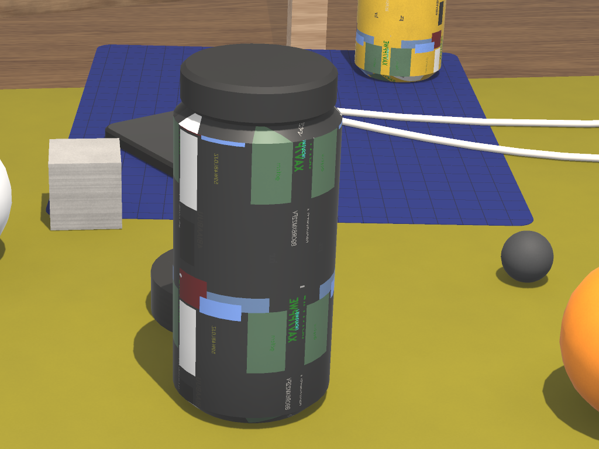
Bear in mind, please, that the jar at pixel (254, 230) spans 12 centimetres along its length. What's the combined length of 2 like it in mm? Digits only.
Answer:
240
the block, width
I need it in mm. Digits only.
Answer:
29
